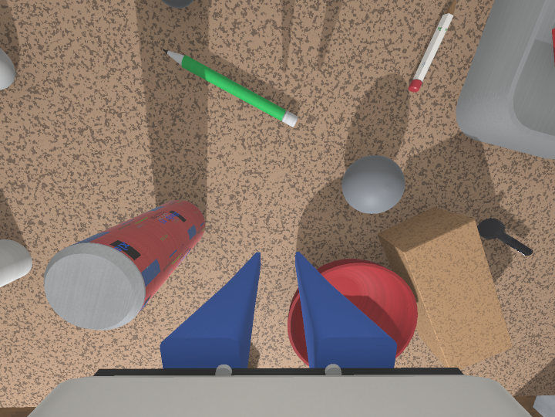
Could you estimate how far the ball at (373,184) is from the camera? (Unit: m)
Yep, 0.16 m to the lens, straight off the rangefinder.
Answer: 0.16 m
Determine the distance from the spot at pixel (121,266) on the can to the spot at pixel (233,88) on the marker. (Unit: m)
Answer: 0.14 m
